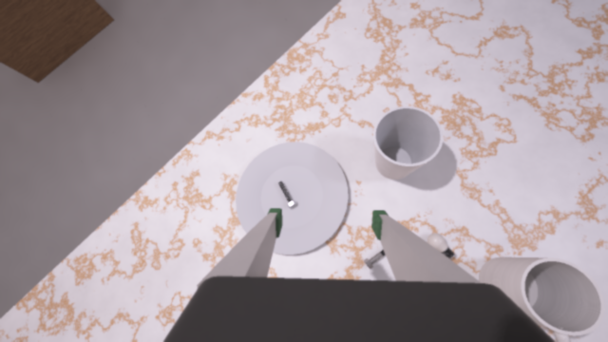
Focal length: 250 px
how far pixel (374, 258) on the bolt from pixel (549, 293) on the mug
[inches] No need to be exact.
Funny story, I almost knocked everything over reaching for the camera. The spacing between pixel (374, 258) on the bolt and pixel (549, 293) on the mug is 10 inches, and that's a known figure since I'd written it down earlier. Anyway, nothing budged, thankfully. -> 10
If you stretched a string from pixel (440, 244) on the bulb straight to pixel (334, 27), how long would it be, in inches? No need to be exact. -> 22
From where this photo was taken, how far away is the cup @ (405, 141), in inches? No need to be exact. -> 19
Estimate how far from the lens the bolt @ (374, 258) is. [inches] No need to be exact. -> 18
